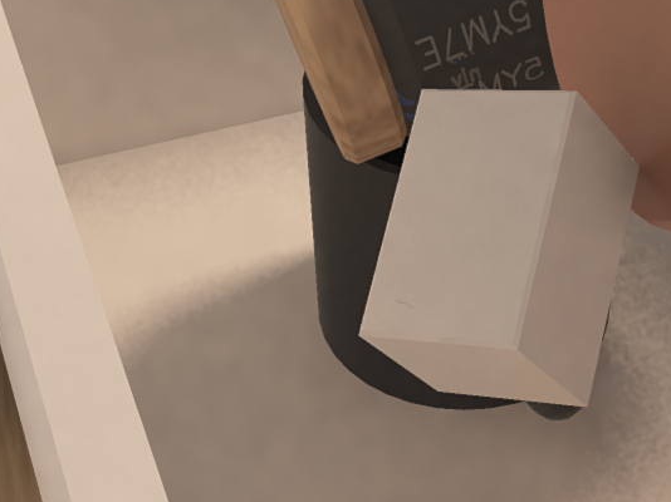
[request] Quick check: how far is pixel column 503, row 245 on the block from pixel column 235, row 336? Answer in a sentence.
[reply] In the real scene, pixel column 503, row 245 on the block and pixel column 235, row 336 are separated by 24.6 cm, point to point.
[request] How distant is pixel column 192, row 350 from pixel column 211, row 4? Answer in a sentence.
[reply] The 3D distance between pixel column 211, row 4 and pixel column 192, row 350 comes to 10.9 cm.
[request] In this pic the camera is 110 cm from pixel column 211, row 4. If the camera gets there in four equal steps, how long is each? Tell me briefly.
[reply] That would be 27.5 cm.
